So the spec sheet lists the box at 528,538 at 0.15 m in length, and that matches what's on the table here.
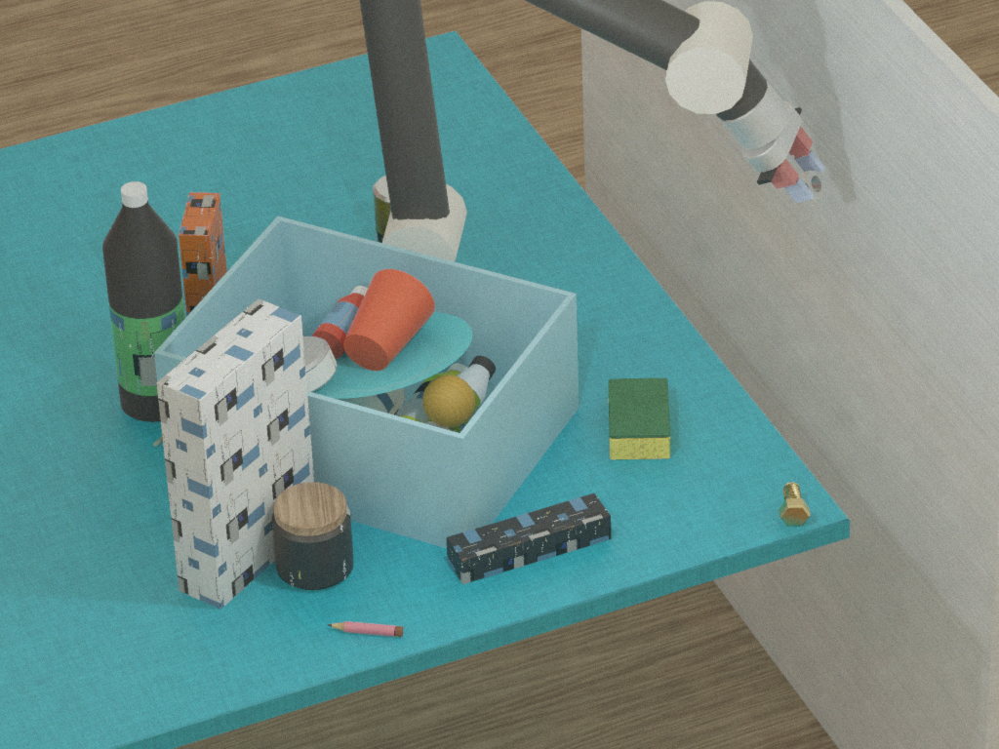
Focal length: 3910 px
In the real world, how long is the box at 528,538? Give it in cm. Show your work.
Real size: about 15.0 cm (given)
Answer: 15.0 cm
